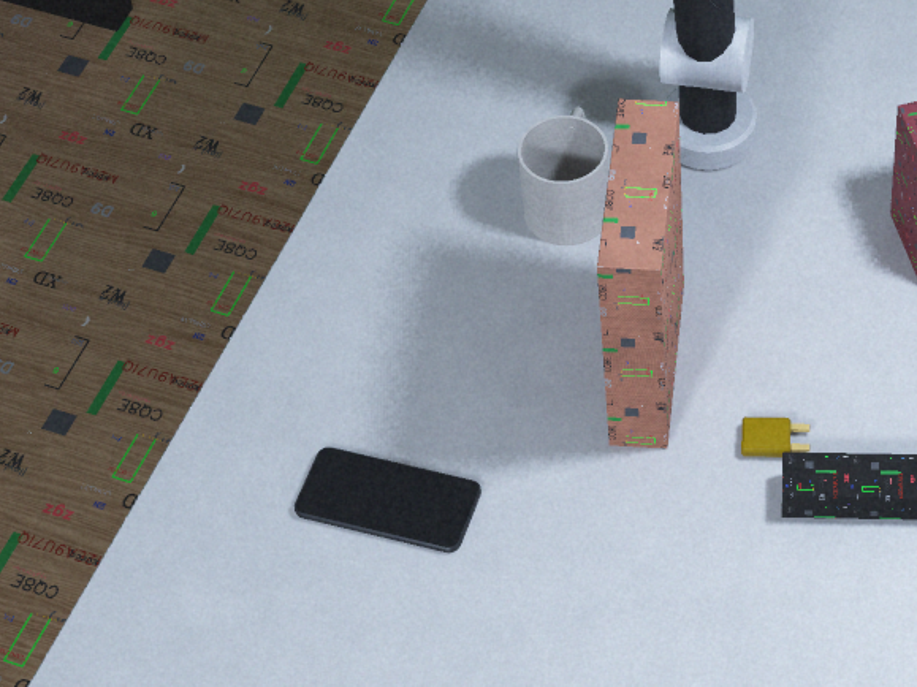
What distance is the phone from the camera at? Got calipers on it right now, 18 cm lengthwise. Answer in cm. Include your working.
Physical size = 18.0 cm (your figure)
Edge pixels: (305, 479), (470, 519)
Size in the image = sqrt((470 - 305)**2 + (519 - 479)**2) = 170 px
Focal length ~ 2690 px
Depth = focal length * physical size / size in the image = 2690 * 18.0 / 170 = 284.8 cm
